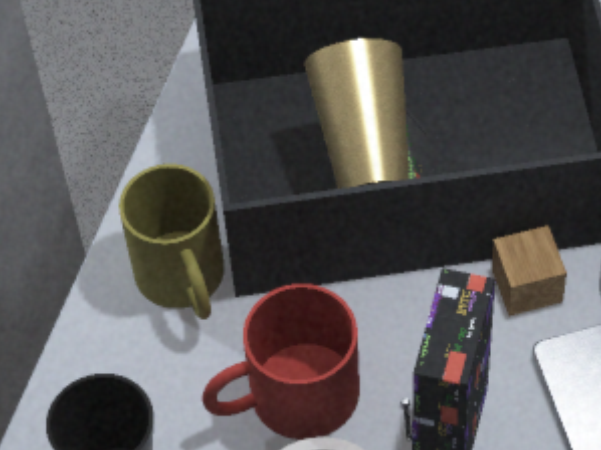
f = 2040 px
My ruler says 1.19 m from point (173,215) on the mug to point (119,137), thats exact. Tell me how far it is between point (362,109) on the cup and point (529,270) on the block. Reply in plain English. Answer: 0.17 m
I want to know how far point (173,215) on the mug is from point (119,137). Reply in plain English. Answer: That's given as 1.19 m.
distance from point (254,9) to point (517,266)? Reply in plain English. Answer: 0.28 m
